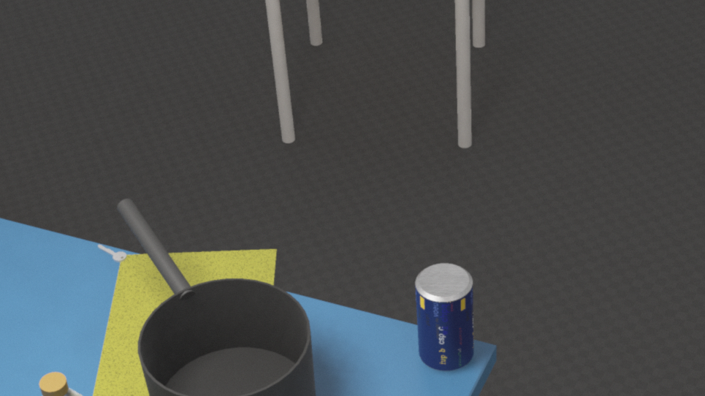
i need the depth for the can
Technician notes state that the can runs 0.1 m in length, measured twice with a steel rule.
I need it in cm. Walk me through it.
Real span ≈ 10.0 cm, as given
Endpoints: (443, 263), (446, 370)
Span in the image = sqrt((446 - 443)^2 + (370 - 263)^2) = 107 px
Focal length ≈ 1460 px
Depth = focal length * real span / span in the image = 1460 * 10.0 / 107 = 136.4 cm
